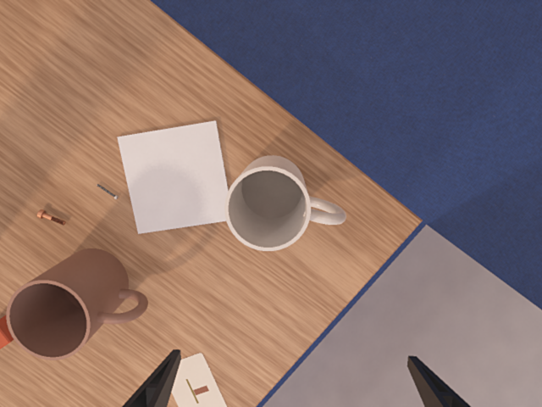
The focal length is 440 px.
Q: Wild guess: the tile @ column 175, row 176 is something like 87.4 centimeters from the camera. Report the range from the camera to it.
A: 45.9 centimeters
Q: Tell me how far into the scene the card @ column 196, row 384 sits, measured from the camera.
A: 50.8 centimeters
